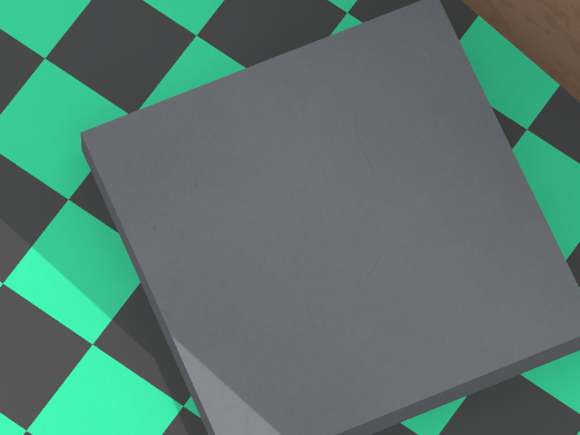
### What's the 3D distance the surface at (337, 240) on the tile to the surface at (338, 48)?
It comes to 33 mm.

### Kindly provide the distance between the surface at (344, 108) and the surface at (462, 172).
Just about 22 mm.

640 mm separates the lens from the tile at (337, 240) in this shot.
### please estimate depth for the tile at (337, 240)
Depth: 640 mm.

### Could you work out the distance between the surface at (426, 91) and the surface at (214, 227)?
41 mm

